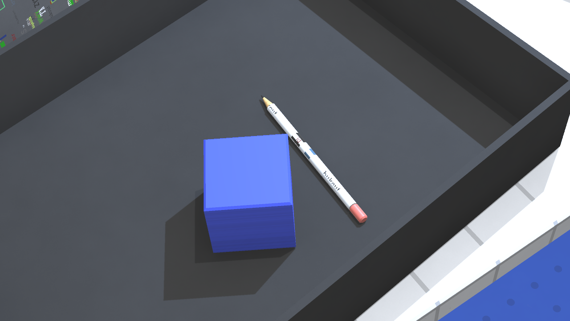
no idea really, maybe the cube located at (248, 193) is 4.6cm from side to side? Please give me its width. about 5.7cm
